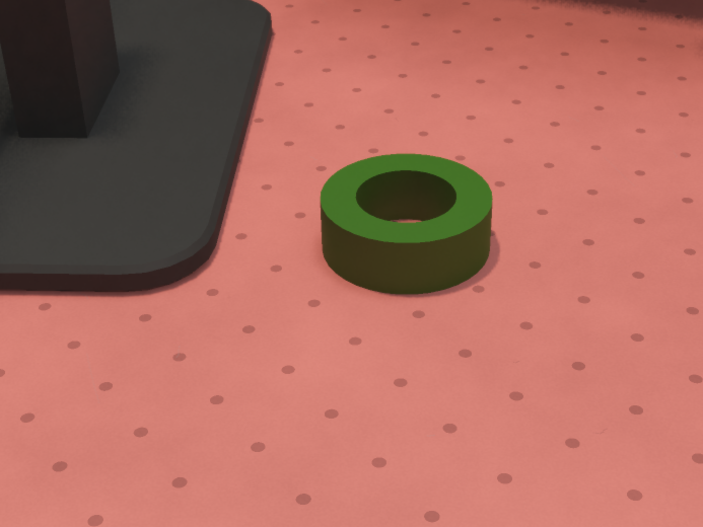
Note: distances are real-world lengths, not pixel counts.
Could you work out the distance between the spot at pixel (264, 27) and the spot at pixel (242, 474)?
10.2 in
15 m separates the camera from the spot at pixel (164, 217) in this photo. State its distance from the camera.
About 15.3 in, going by the photo. Is 15 m a typo?
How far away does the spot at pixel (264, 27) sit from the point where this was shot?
20.2 in
